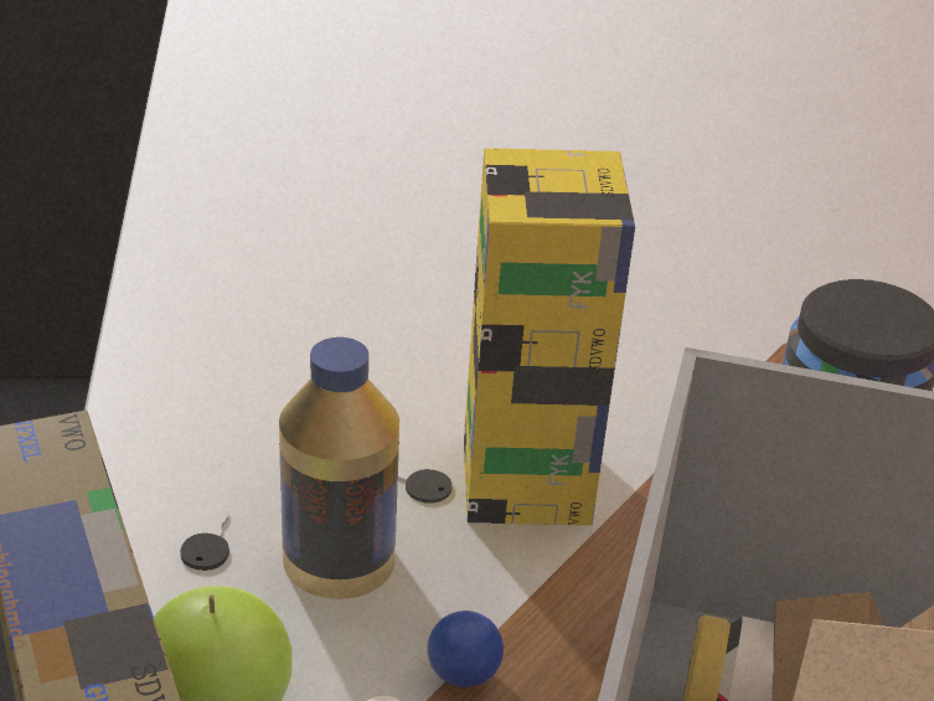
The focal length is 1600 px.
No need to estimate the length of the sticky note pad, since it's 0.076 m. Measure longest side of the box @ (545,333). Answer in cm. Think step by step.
Depth ~ 88.8 cm
Edges: (536, 524), (562, 150)
Apparent size = sqrt((562 - 536)**2 + (524 - 150)**2) = 375 px
True size = depth * apparent size / focal length = 88.8 * 375 / 1600 = 20.8 cm
